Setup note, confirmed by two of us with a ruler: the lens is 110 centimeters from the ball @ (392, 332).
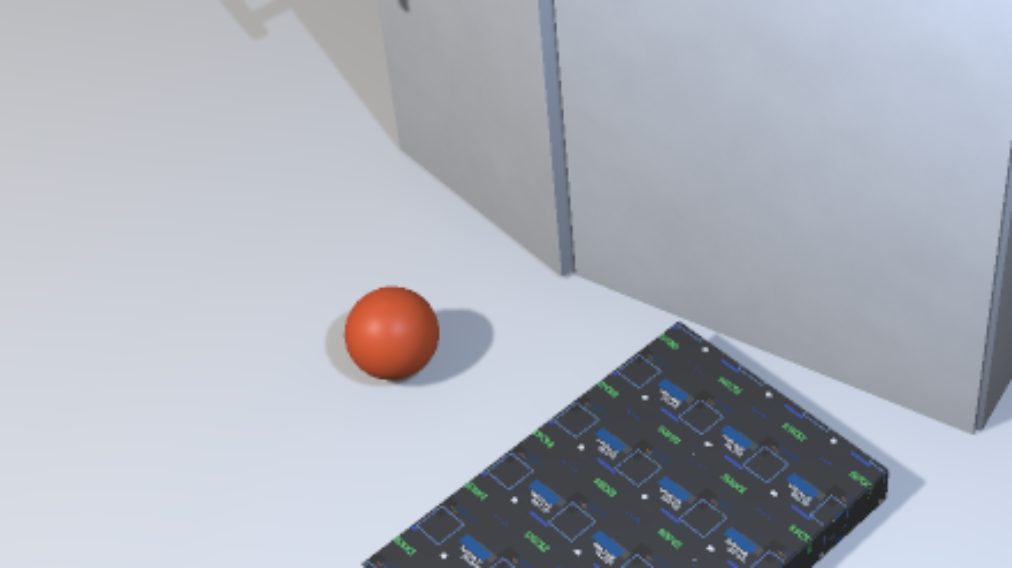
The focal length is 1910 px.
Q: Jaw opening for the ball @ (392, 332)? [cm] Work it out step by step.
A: Distance from the camera = 110.0 cm (from the question)
Endpoints: (346, 333), (438, 333)
Size in pixels = 438 - 346 = 92 px
Physical size = distance from the camera * size in pixels / focal length = 110.0 * 92 / 1910 = 5.3 cm
